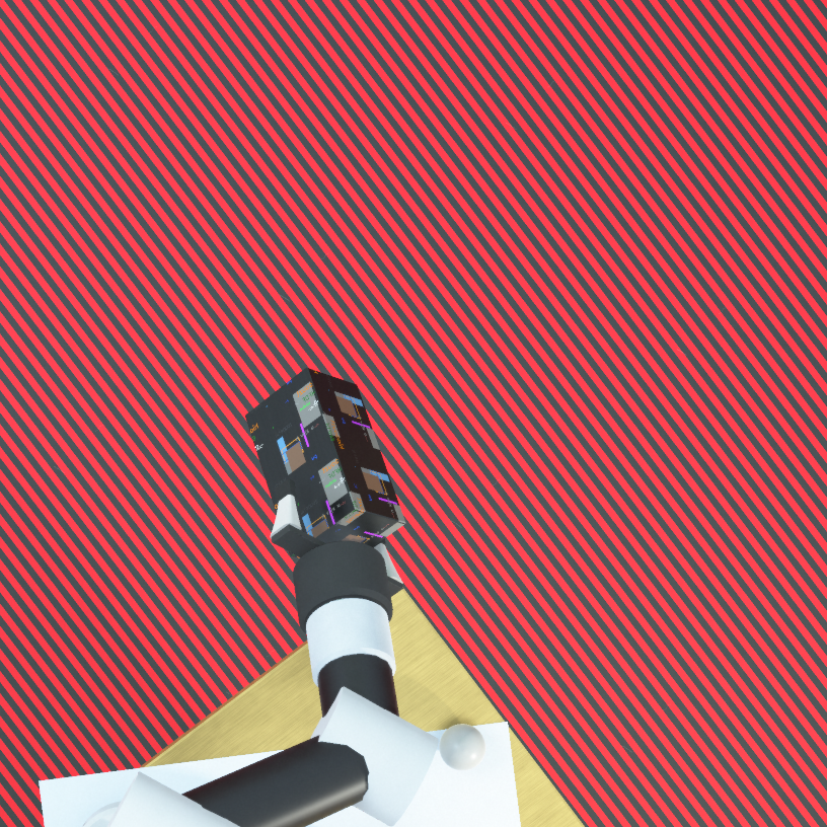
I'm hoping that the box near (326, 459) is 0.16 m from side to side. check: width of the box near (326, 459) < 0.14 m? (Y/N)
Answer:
Y
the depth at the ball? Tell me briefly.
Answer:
Its depth is about 1.86 m.
